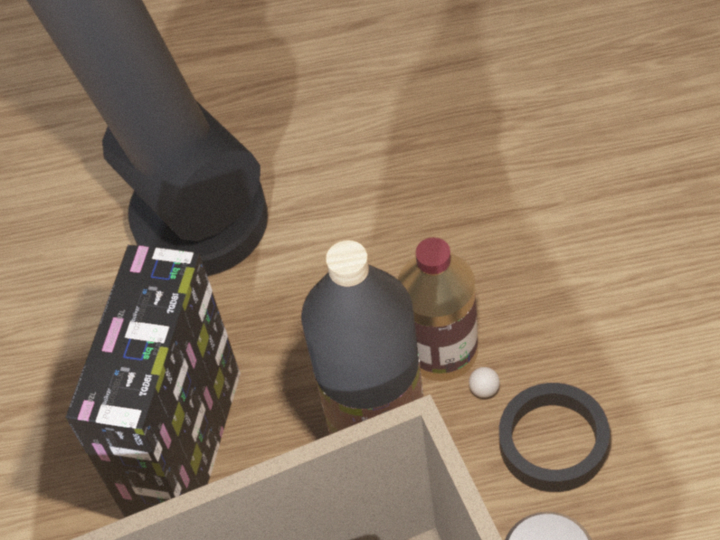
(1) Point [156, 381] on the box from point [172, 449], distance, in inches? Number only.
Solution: 3.4
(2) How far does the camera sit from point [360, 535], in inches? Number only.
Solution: 47.1
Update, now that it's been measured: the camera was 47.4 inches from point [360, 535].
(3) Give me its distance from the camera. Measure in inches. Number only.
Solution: 47.4
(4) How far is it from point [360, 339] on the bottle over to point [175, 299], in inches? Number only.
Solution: 7
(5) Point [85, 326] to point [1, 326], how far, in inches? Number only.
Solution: 3.4
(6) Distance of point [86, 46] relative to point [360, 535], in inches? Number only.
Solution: 18.4
